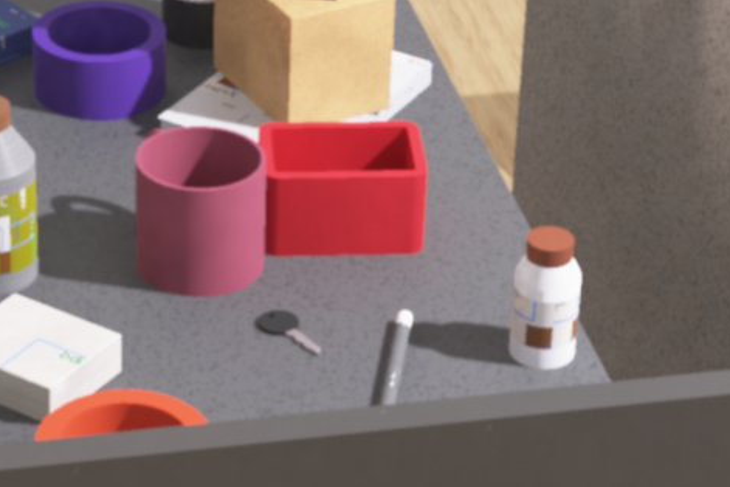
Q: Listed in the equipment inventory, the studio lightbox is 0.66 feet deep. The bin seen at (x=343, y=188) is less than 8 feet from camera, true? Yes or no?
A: yes
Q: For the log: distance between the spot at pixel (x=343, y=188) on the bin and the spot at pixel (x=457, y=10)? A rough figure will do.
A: 7 feet
